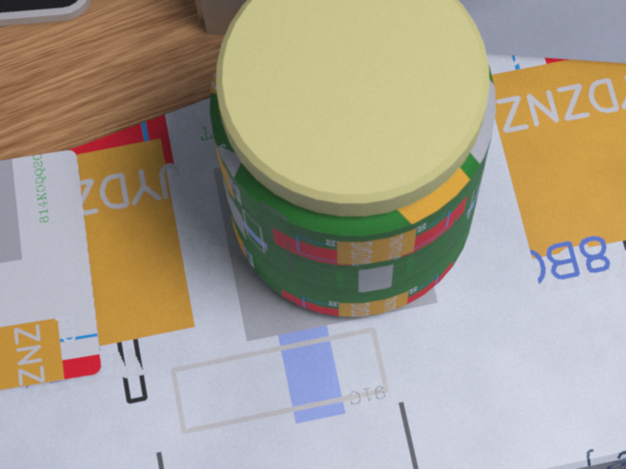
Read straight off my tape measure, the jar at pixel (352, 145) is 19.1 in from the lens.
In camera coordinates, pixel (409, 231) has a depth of 19.9 in.
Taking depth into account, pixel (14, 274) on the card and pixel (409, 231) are 7.2 in apart.
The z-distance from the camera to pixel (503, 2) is 23.2 in.
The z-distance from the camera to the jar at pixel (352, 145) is 19.1 in.
